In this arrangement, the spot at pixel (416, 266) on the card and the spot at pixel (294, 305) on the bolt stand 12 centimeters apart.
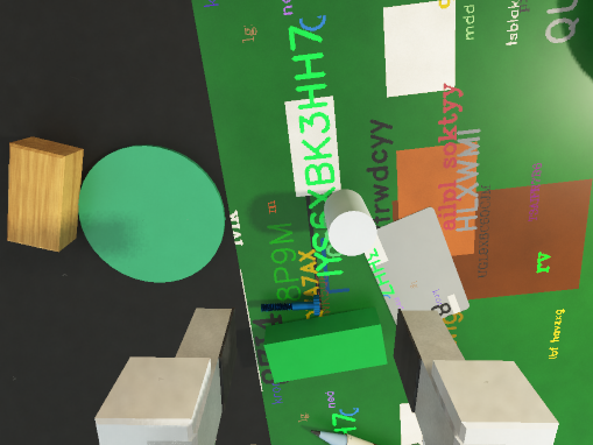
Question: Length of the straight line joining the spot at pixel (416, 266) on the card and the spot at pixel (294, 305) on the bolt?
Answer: 12 centimeters

